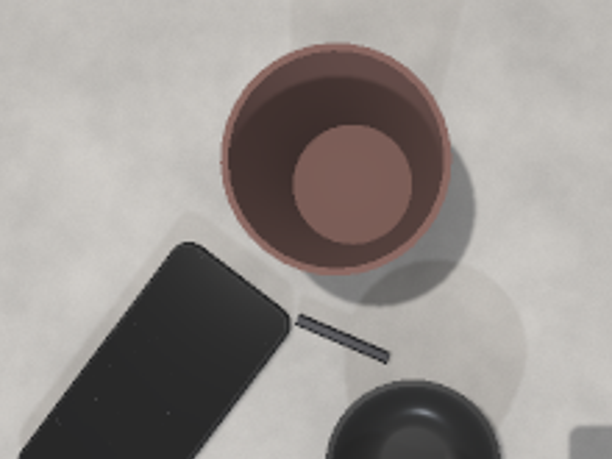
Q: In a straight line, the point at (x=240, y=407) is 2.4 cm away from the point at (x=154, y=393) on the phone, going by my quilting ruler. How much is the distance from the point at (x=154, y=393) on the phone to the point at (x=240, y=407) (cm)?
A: 2.4 cm.
